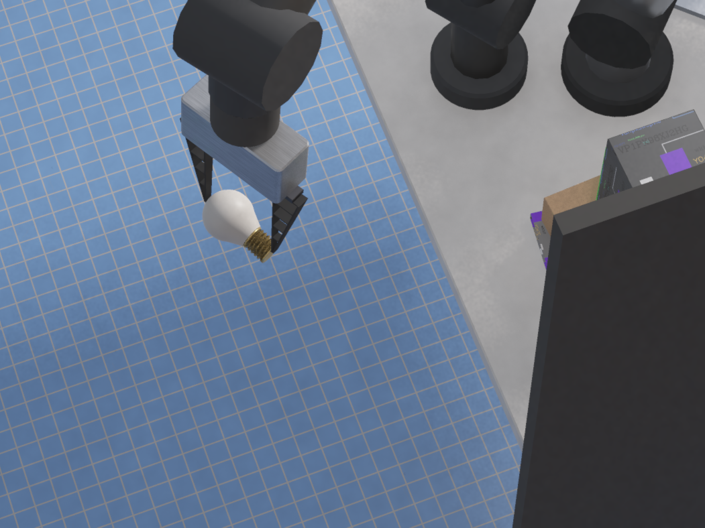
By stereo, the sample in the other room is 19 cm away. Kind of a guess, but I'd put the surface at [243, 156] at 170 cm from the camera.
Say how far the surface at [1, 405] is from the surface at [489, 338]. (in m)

1.14

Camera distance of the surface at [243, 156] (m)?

1.84

